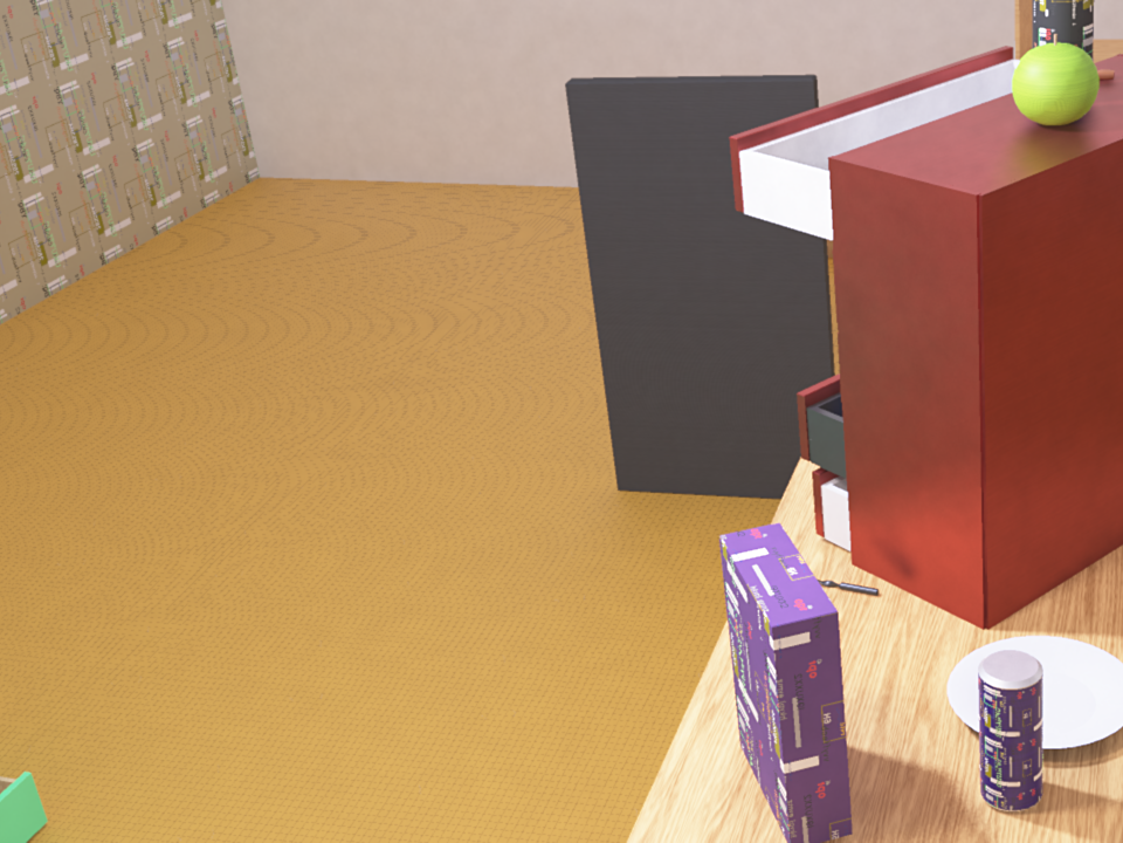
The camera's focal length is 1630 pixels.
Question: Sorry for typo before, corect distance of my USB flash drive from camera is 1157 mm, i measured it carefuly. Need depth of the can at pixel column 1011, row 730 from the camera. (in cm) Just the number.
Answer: 133

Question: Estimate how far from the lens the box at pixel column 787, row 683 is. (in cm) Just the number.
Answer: 128

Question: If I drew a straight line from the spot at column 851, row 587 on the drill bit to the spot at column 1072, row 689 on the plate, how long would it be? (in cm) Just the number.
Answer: 28

